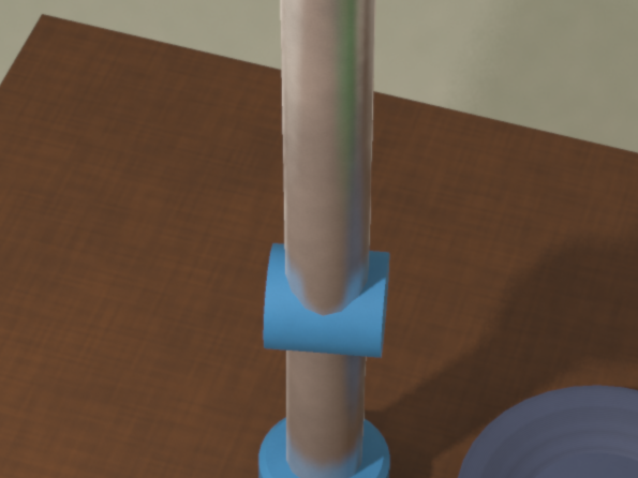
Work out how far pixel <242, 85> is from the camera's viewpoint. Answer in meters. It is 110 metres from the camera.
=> It looks closer to 1.76 metres, so I'd double-check that 110 metres.
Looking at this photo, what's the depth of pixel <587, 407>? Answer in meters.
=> Roughly 1.55 metres.
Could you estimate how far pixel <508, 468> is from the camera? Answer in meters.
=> Looks like 1.52 metres.
